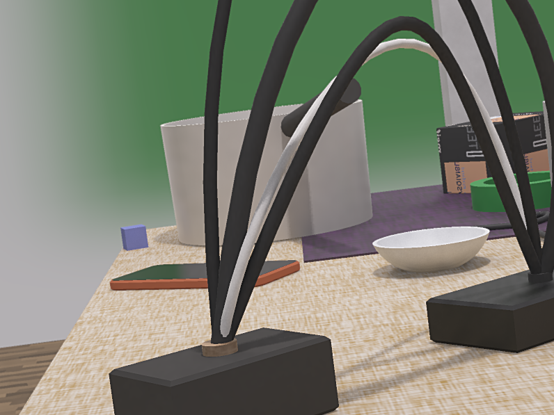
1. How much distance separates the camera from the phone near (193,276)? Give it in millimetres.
1073
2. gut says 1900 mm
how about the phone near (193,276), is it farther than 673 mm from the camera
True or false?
true
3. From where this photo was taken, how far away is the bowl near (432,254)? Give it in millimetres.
981
